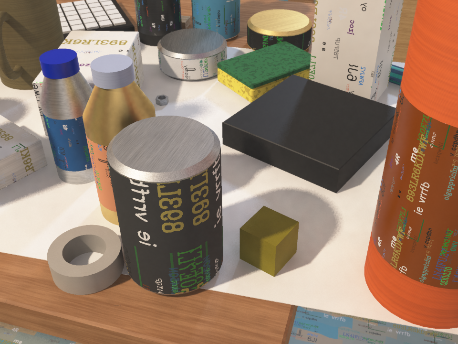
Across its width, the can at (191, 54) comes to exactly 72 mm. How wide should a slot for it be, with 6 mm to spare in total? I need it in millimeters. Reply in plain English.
That comes to 78 mm.
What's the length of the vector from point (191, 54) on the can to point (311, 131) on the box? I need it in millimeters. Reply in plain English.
The distance from point (191, 54) on the can to point (311, 131) on the box is 172 mm.
